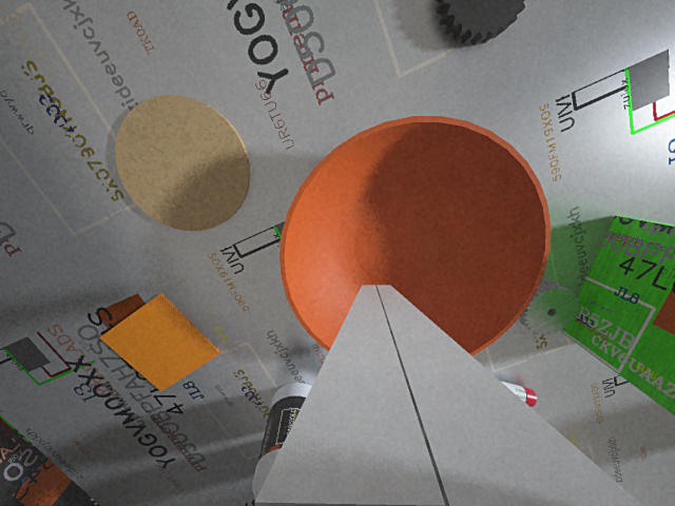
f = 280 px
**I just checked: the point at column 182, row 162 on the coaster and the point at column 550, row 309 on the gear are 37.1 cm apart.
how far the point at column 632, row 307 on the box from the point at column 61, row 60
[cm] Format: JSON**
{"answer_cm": 49.7}

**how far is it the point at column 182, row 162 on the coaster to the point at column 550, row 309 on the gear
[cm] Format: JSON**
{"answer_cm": 37.1}

